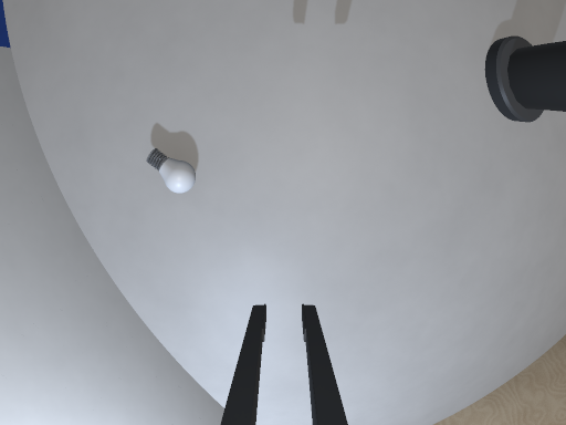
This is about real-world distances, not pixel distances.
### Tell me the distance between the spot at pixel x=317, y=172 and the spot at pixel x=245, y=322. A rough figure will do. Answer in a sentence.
The spot at pixel x=317, y=172 and the spot at pixel x=245, y=322 are 17 cm apart.

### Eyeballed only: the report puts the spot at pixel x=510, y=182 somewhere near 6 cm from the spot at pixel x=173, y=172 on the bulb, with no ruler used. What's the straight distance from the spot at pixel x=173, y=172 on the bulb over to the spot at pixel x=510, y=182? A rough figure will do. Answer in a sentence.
The segment joining the spot at pixel x=173, y=172 on the bulb and the spot at pixel x=510, y=182 has a length of 33 cm.

